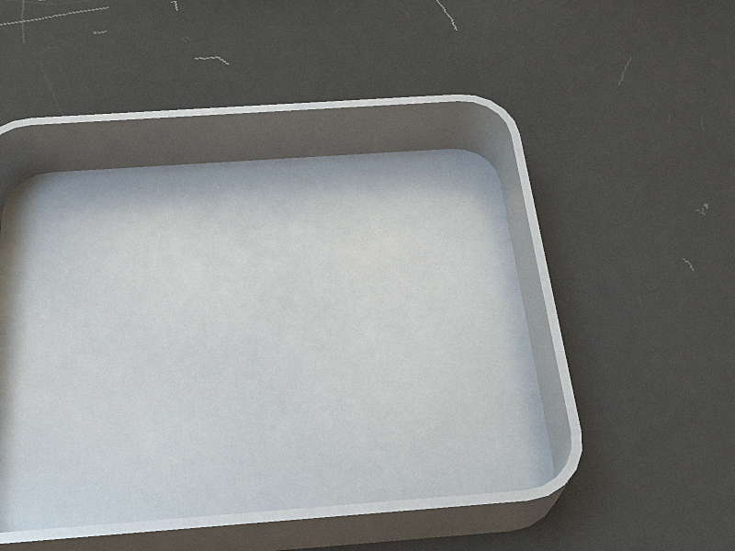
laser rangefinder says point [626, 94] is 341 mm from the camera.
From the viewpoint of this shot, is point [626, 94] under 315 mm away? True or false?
False.

